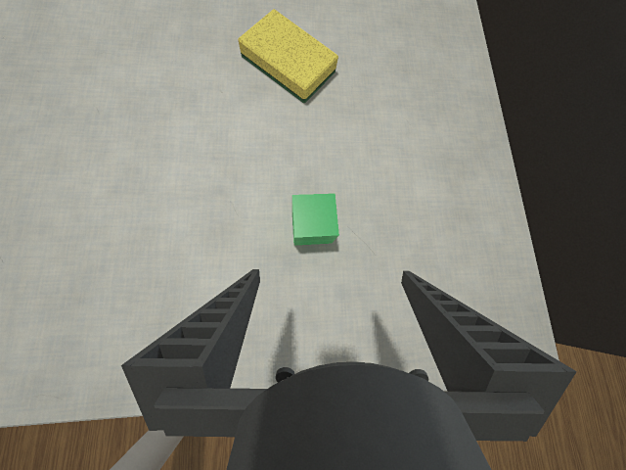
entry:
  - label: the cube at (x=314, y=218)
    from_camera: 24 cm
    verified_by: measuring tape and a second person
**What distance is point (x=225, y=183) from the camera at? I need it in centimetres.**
28.5

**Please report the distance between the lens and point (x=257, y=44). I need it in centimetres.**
30.2

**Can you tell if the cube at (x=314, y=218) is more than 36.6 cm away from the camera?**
No.

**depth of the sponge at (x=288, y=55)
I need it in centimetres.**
30.3

